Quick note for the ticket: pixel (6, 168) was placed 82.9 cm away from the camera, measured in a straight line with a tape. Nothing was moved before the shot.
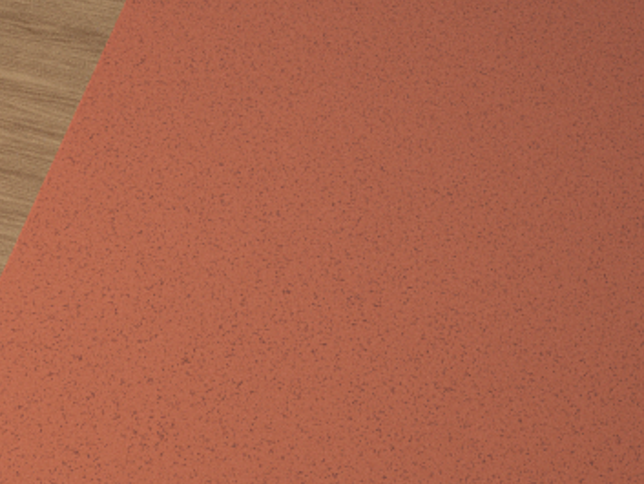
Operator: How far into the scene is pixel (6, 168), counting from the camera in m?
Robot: 0.829 m
